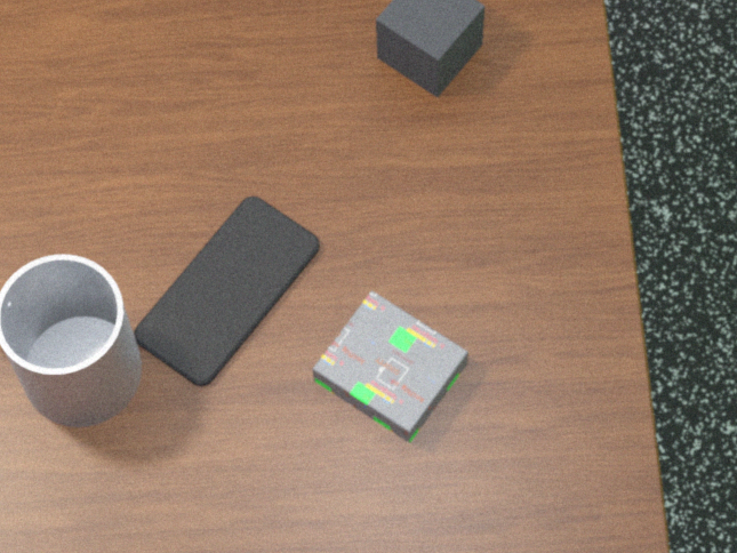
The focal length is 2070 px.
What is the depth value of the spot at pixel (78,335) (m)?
It's 1.49 metres away.
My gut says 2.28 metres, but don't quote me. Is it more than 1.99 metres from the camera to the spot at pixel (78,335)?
No.
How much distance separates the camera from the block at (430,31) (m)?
Somewhere near 1.52 metres.
